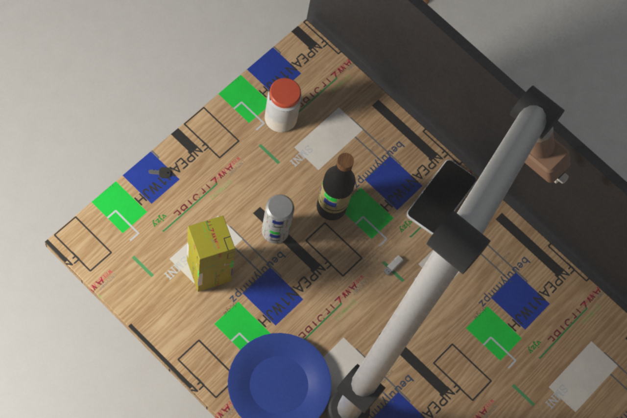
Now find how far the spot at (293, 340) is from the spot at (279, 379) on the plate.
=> 0.08 m
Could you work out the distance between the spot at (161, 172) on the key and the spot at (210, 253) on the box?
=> 0.31 m
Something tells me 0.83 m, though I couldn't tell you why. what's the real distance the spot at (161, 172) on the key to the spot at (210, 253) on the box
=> 0.31 m
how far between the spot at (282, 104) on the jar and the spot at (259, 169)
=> 0.15 m
